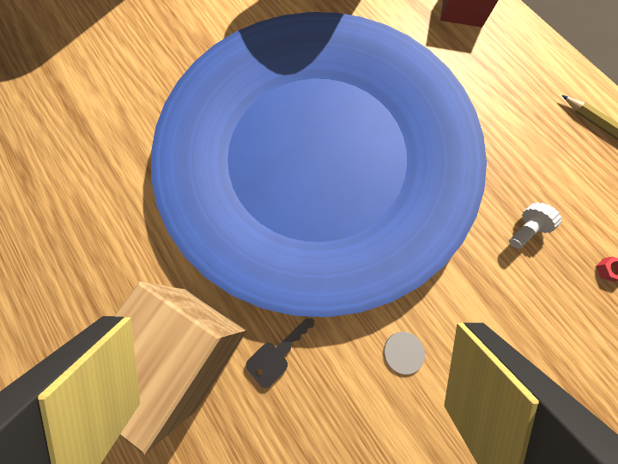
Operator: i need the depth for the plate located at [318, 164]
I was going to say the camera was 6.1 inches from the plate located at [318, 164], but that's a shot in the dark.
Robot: Looks like 8.2 inches.
